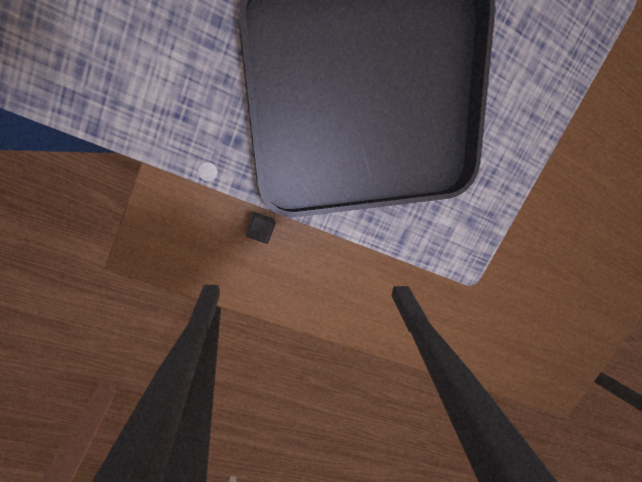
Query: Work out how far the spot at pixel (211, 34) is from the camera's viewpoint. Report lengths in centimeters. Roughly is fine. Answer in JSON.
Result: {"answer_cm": 26}
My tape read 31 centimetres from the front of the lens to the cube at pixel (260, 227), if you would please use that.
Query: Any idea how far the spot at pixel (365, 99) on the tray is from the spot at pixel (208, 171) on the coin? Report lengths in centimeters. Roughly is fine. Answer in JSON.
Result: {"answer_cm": 18}
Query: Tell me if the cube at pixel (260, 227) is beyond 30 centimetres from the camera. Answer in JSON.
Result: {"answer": true}
